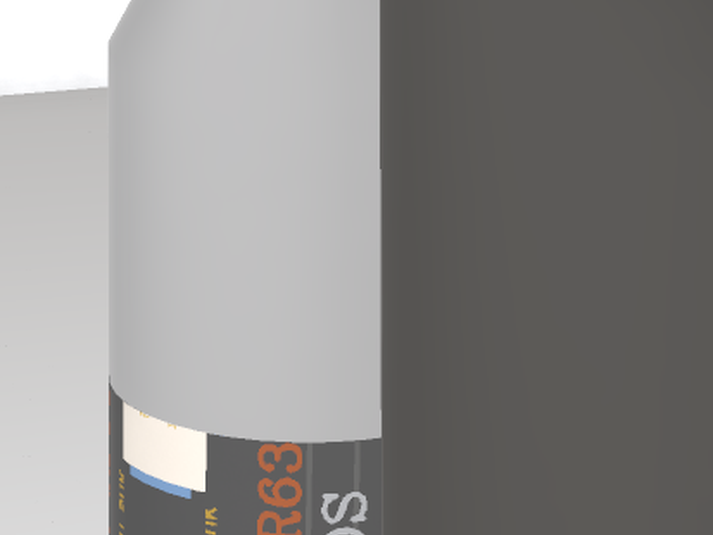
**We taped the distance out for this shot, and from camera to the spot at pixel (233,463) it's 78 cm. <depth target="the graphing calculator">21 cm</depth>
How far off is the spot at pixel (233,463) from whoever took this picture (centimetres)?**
The depth is 78 cm.

